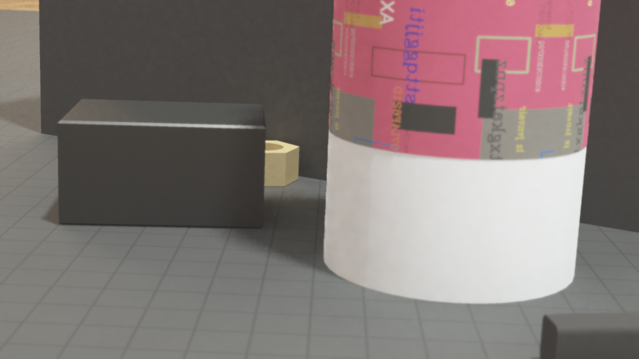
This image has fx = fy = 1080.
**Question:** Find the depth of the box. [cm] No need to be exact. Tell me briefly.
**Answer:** 35 cm, roughly.

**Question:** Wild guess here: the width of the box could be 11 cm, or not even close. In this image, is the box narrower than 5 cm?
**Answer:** no

